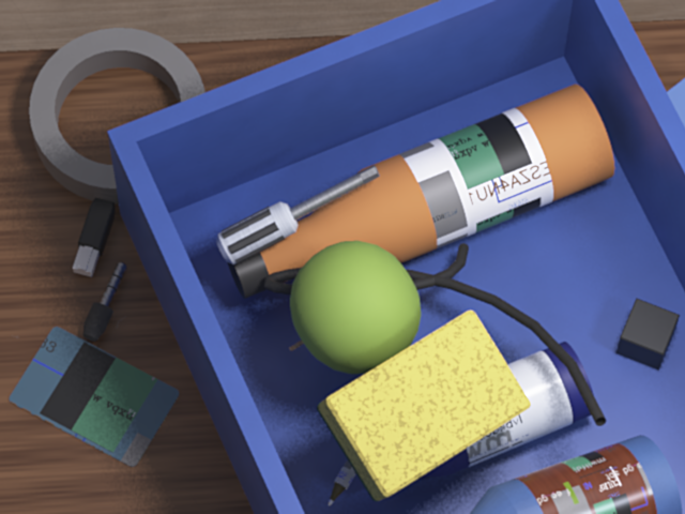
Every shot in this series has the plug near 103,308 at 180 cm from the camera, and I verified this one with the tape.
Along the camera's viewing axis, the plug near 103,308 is 180 cm out.
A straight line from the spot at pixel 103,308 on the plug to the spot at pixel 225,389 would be 15 cm long.
